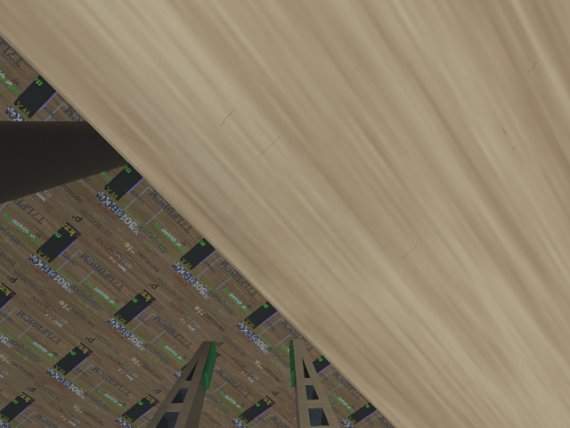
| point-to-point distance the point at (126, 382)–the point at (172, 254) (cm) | 44.2 |
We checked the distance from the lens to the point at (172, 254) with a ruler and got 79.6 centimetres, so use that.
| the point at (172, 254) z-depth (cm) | 79.6 |
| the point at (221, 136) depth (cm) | 12 |
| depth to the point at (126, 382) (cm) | 90.1 |
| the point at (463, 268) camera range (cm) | 14.4 |
